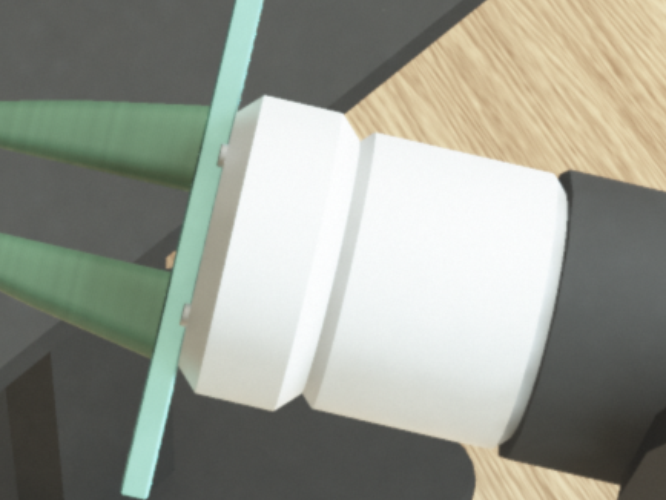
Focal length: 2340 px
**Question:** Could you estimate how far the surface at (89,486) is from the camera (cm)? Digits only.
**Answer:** 82.6

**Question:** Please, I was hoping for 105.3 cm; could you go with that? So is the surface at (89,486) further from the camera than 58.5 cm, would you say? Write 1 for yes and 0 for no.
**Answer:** 1

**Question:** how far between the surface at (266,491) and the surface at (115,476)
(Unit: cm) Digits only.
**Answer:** 6.1

